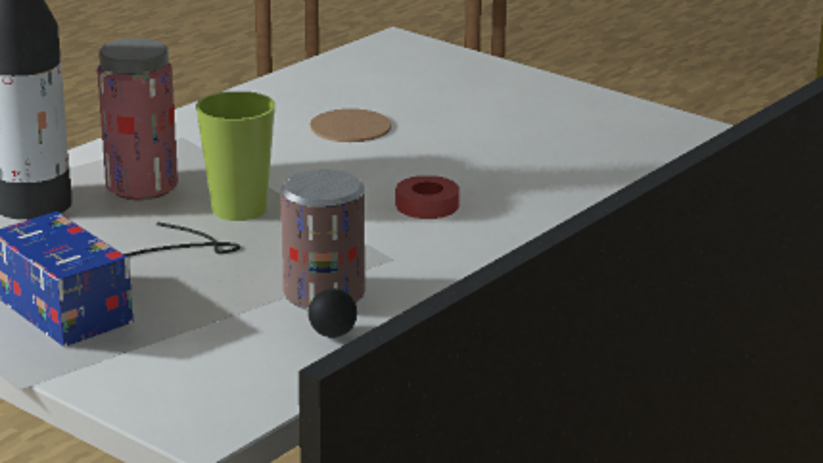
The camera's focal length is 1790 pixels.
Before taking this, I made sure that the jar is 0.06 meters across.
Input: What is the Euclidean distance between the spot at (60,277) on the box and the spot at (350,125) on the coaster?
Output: 0.47 meters
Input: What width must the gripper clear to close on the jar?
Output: 0.06 meters
